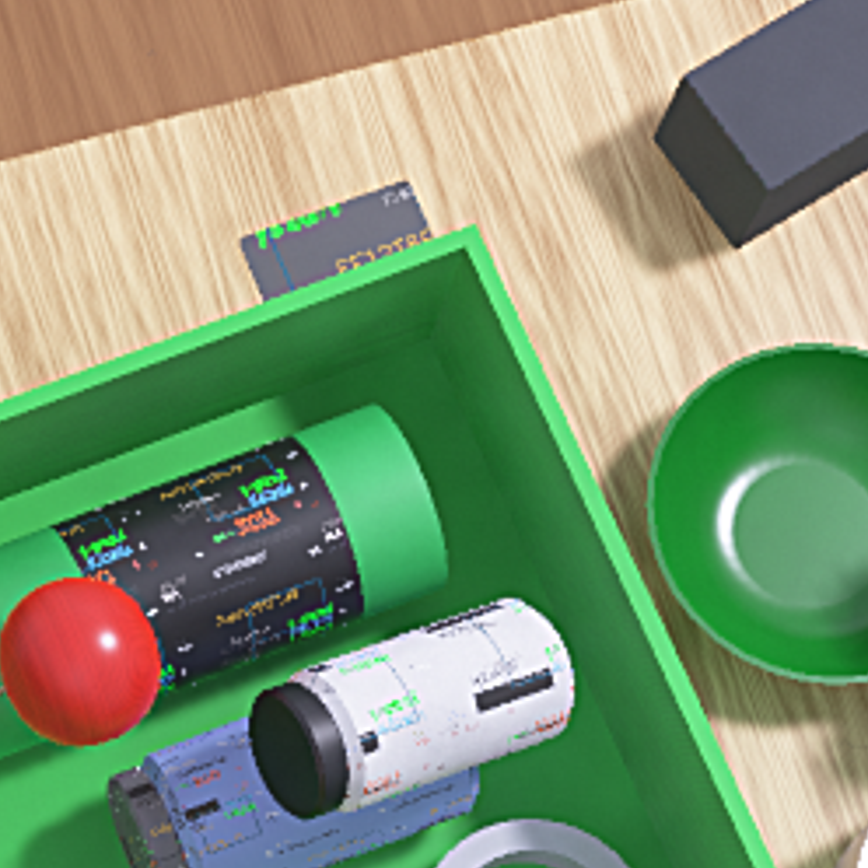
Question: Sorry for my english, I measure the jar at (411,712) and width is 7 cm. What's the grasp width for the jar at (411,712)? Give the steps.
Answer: True size ≈ 7.0 cm (as stated)
So the width is 7.0 cm.
